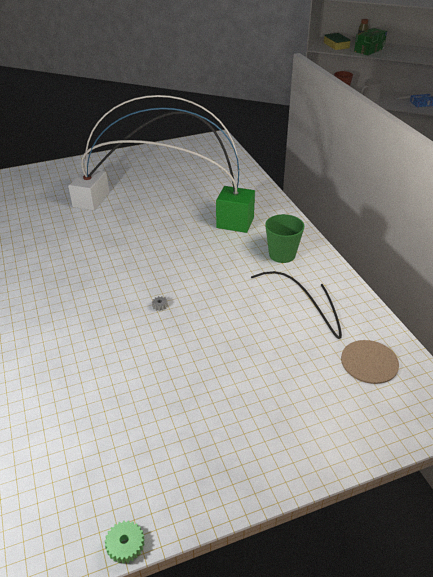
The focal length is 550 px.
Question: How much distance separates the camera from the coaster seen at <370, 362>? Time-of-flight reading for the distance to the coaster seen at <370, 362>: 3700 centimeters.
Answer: I think there's been a mix-up: it looks like 100 centimeters, not 3700 centimeters.

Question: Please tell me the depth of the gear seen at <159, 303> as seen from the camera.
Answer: 111.3 centimeters.

